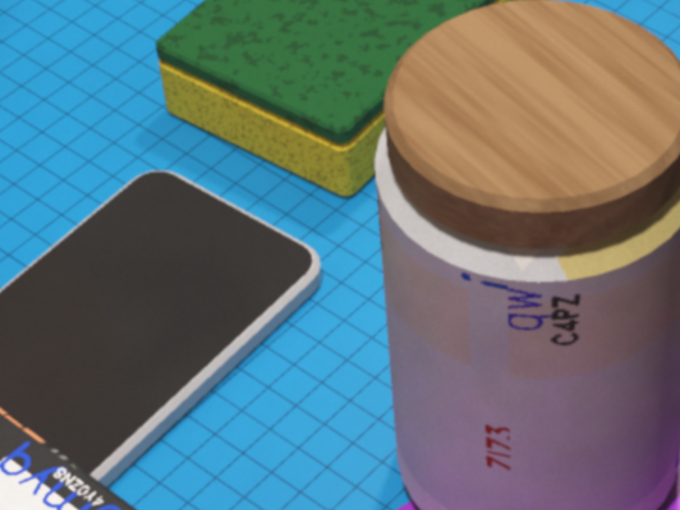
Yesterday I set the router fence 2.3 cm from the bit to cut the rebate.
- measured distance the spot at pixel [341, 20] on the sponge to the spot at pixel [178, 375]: 12.8 cm
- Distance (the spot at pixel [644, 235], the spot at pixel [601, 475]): 7.5 cm
